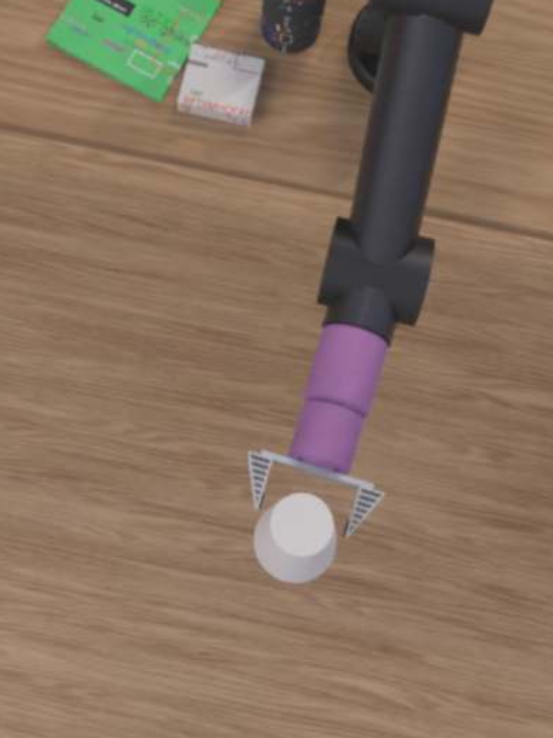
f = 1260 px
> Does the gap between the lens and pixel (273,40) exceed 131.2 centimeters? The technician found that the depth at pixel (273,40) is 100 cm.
no
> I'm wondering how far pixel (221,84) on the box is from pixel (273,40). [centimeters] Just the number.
5.7
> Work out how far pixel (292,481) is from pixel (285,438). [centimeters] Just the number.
5
